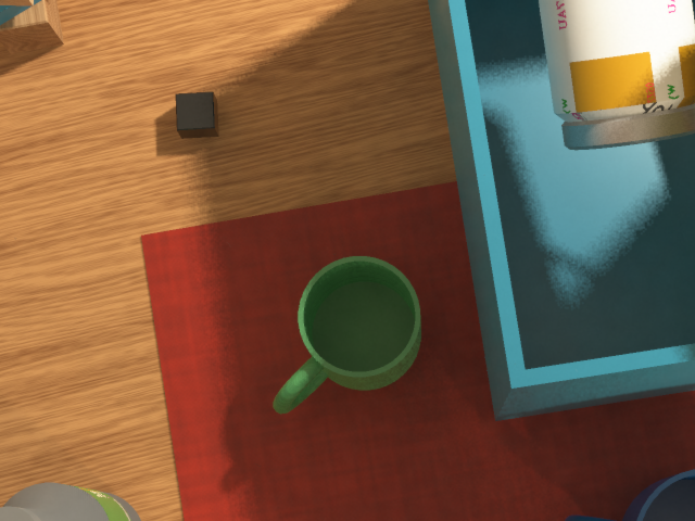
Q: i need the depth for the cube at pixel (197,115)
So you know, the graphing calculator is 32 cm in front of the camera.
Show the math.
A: Physical span ≈ 2.5 cm
Endpoints: (176, 116), (217, 113)
Span in the image = √((217 − 176)² + (116 − 113)²) = 41 px
Focal length ≈ 1810 px
Depth = focal length × physical span ÷ span in the image = 1810 × 2.5 ÷ 41 = 110.4 cm
